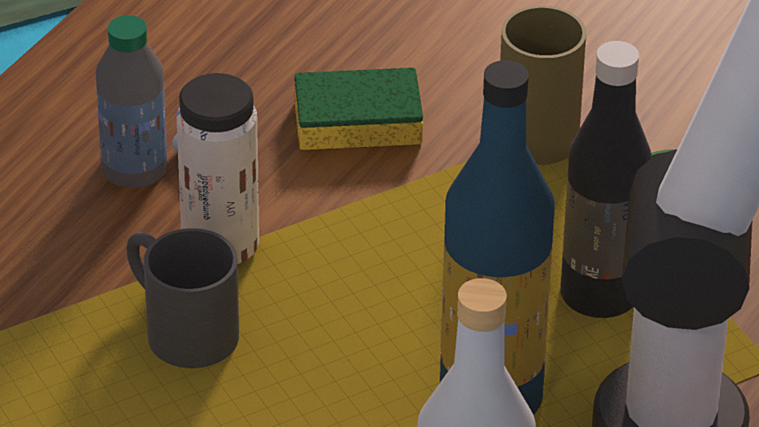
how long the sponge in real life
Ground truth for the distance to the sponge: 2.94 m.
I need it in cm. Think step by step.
Depth = 294.0 cm (as stated)
Edge pixels: (296, 111), (421, 105)
Size in the image = √((421 − 296)² + (111 − 105)²) = 125 px
Focal length ≈ 3130 px
Actual size = depth × size in the image ÷ focal length = 294.0 × 125 ÷ 3130 = 11.7 cm
